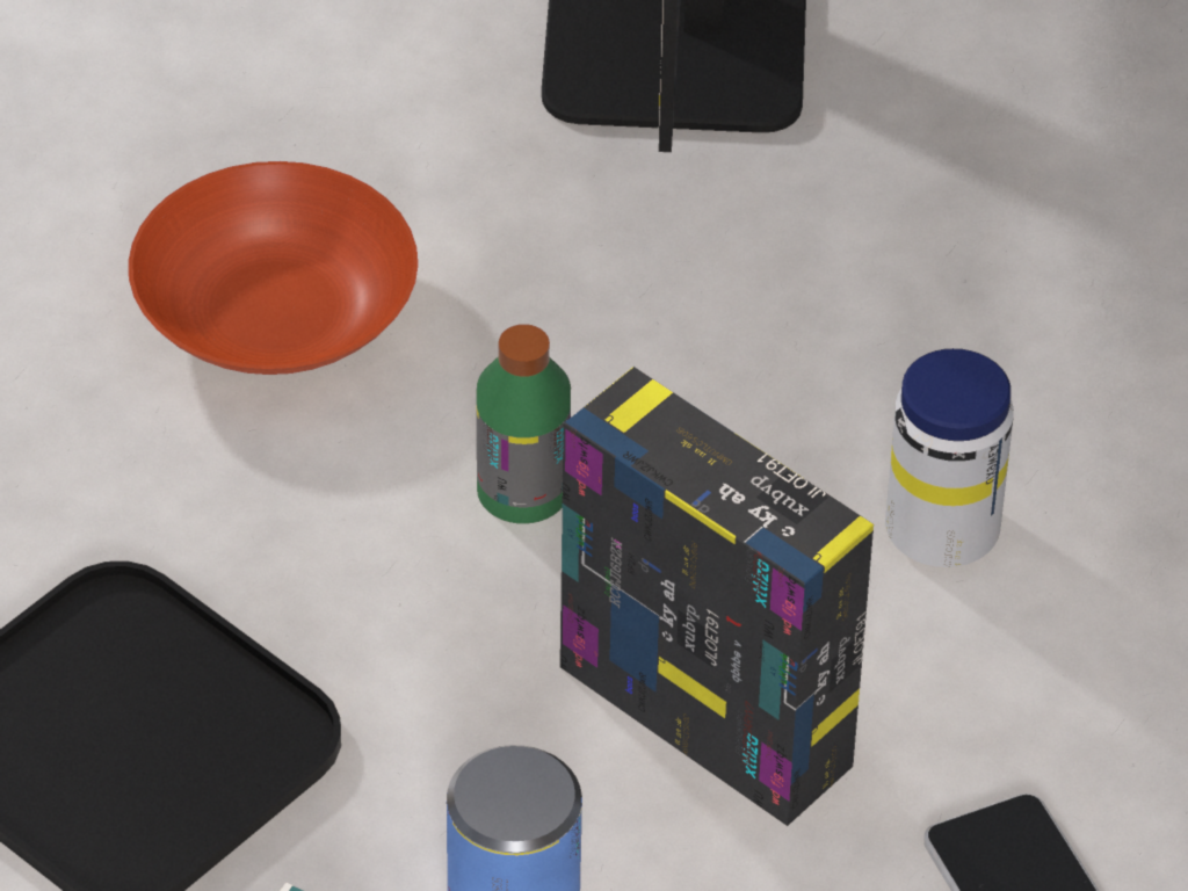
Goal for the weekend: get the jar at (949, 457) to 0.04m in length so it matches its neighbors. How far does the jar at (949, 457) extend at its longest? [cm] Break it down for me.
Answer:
Distance ~ 292.3 cm
Endpoints: (936, 565), (961, 349)
Span in pixels = sqrt((961 - 936)**2 + (565 - 349)**2) = 217 px
Focal length ~ 4960 px
Actual span = distance * span in pixels / focal length = 292.3 * 217 / 4960 = 12.8 cm
